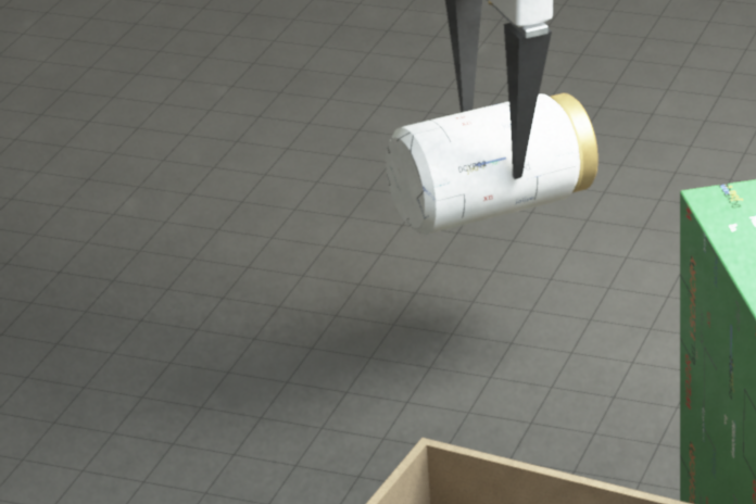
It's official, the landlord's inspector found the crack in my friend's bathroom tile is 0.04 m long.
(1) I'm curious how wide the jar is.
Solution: 0.08 m.
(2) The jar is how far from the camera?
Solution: 1.73 m.
